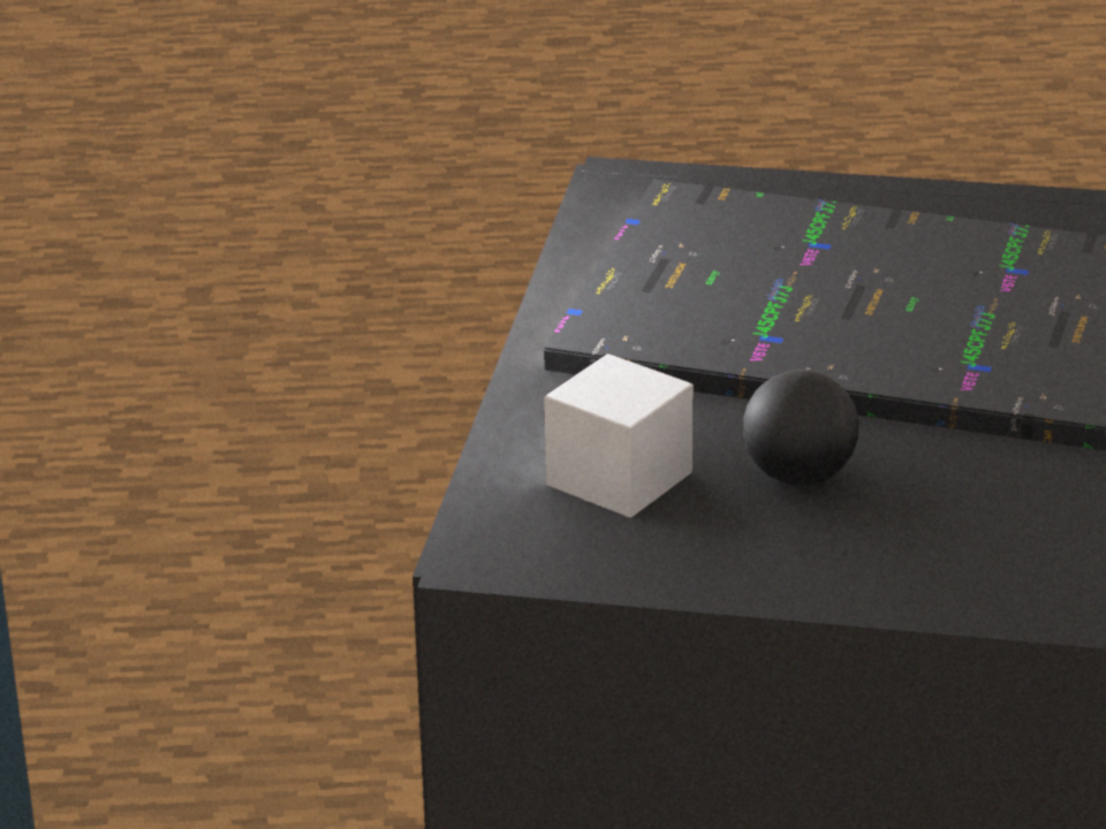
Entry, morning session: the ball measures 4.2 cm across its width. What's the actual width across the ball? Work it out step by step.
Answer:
Actual size = 4.2 cm (as stated)
There's nothing to calculate: the width is 4.2 cm.
